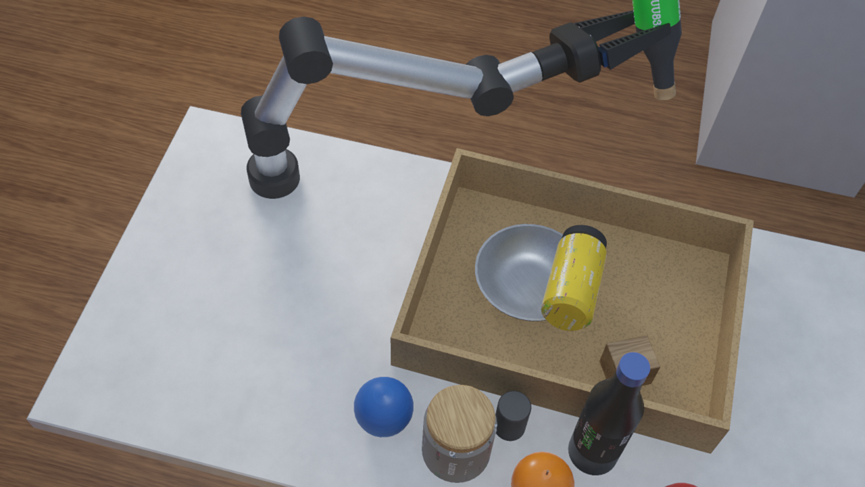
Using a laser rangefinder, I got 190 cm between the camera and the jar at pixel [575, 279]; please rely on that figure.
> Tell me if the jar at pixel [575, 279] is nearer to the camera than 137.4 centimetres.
no
